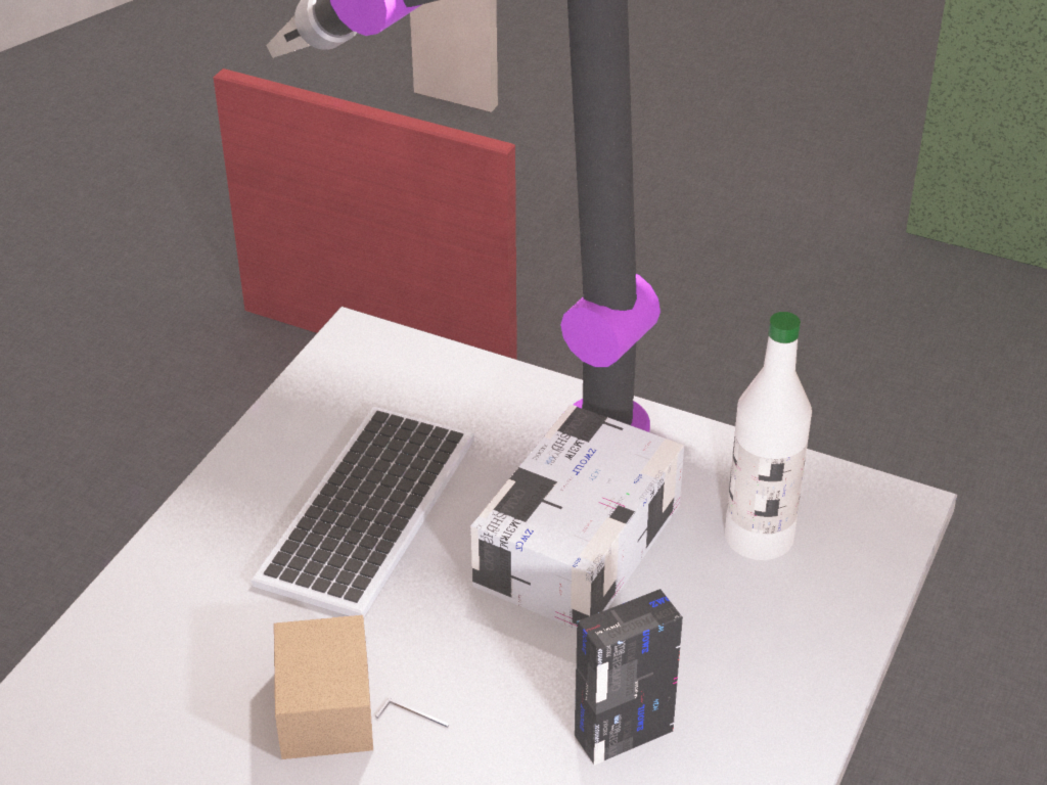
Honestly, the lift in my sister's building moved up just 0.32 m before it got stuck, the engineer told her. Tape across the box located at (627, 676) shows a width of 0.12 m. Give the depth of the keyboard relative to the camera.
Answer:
2.34 m.
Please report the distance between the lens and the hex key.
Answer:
2.11 m.
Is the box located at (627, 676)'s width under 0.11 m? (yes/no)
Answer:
No.
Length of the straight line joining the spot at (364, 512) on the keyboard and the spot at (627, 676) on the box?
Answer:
0.52 m.
